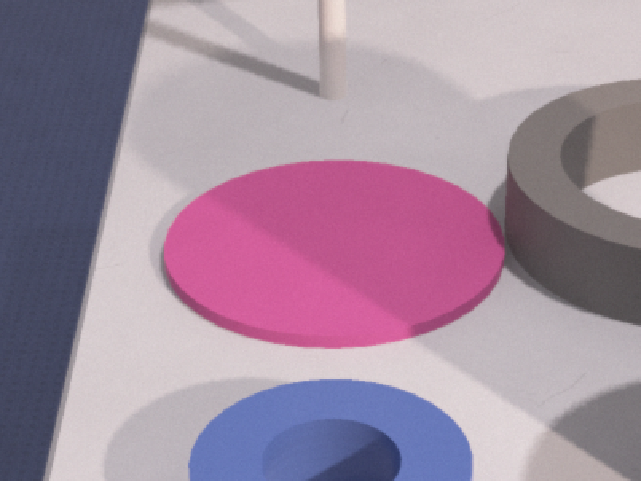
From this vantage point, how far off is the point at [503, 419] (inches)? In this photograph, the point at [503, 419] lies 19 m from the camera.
About 19 inches, going by the photo. Is 19 m a typo?
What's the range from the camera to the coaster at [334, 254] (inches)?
About 21.5 inches
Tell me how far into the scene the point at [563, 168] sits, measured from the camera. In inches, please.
About 22.3 inches
